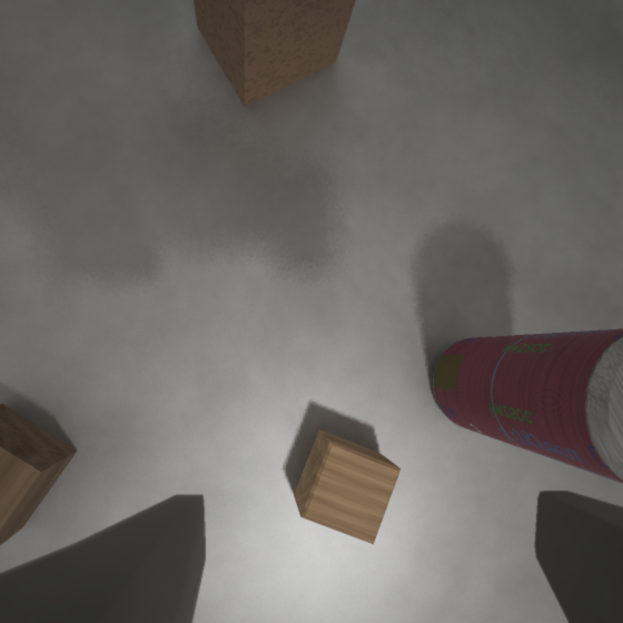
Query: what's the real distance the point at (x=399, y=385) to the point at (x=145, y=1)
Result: About 263 mm.
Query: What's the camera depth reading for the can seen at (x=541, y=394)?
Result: About 174 mm.
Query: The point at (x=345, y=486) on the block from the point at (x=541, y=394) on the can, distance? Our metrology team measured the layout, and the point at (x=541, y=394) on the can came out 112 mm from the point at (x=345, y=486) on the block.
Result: 112 mm.
